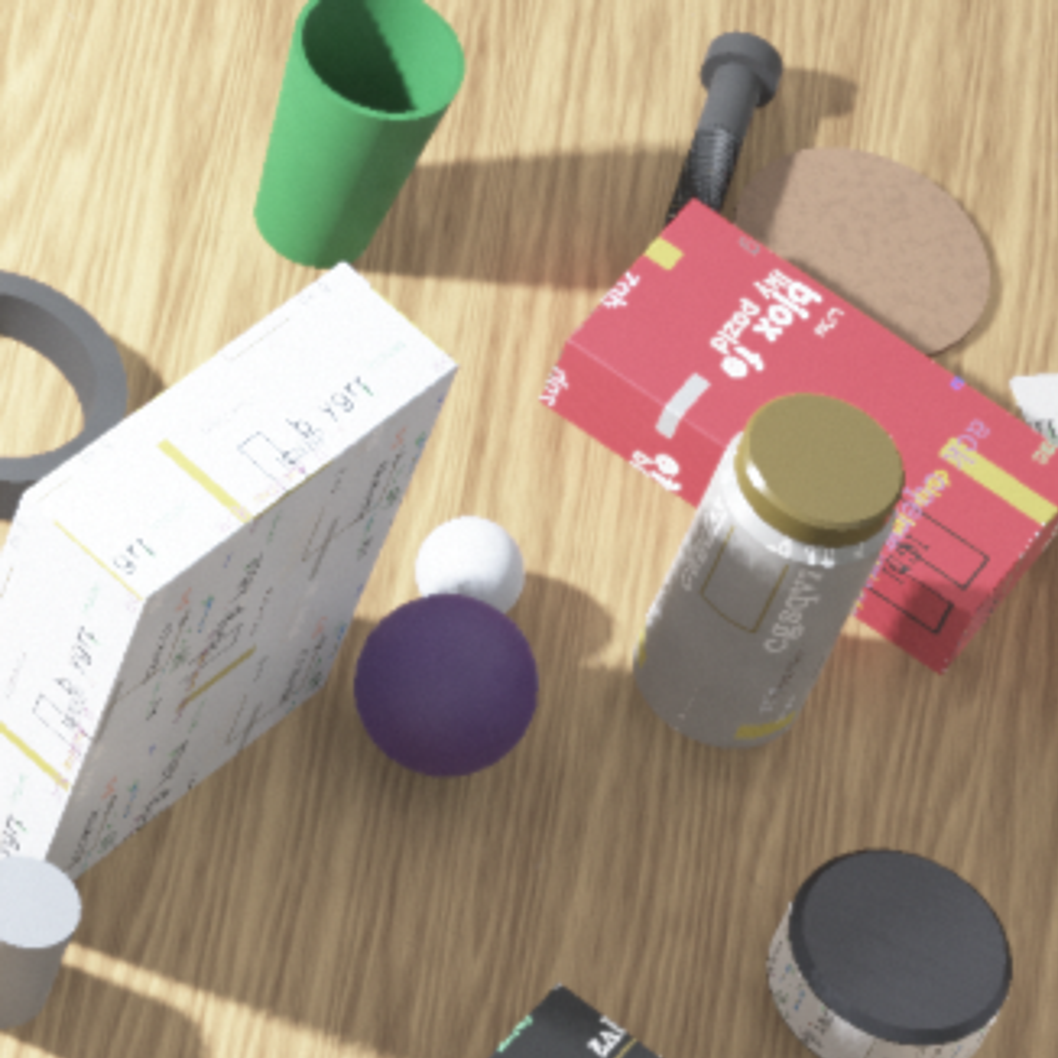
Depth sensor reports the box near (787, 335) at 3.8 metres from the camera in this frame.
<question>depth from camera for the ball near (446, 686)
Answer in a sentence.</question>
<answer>Relative to the camera, the ball near (446, 686) sits at a depth of 3.58 metres.</answer>
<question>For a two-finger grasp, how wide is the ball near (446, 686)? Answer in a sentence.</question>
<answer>In reality, the ball near (446, 686) is 0.08 metres wide.</answer>
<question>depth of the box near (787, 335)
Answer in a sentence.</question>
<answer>The distance between the lens and the box near (787, 335) is 3.8 metres.</answer>
